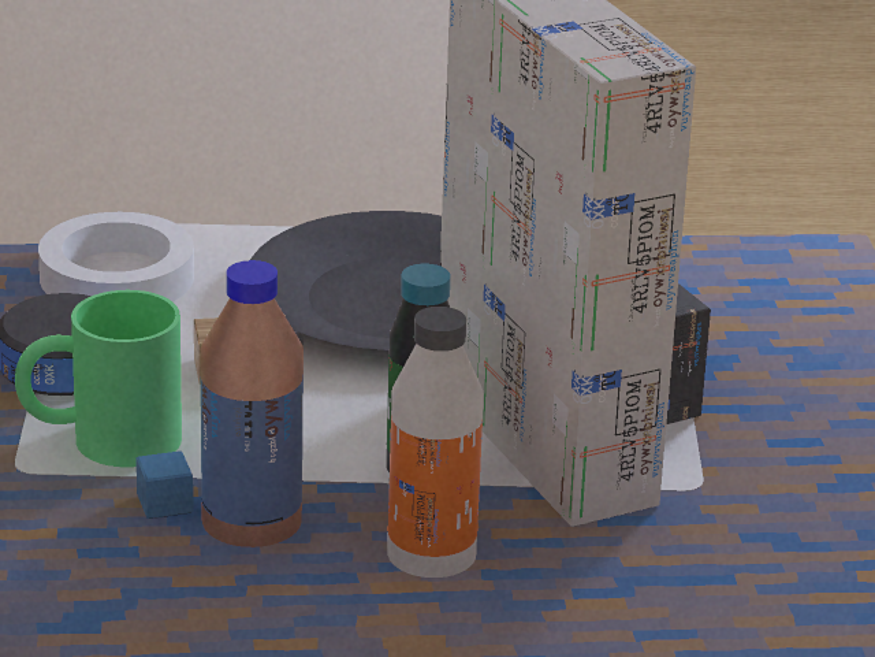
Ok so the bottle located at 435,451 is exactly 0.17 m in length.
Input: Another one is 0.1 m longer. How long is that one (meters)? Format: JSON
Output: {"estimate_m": 0.27}
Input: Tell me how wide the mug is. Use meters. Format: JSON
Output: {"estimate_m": 0.1}
